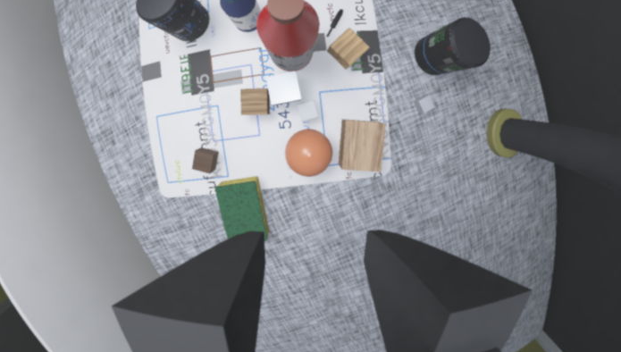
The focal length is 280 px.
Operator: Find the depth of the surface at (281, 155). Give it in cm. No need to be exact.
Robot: 42
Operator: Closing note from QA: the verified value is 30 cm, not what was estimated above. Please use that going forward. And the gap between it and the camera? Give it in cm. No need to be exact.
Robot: 30
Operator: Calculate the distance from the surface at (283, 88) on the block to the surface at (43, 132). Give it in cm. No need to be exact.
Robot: 39
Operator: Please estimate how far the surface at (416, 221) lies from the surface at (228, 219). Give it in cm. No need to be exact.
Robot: 23
